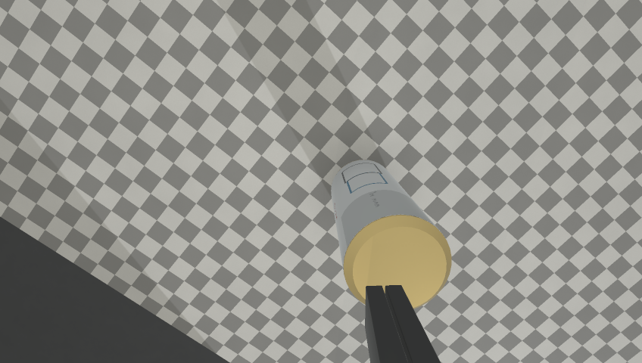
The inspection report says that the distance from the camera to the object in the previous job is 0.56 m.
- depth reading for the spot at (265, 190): 0.29 m
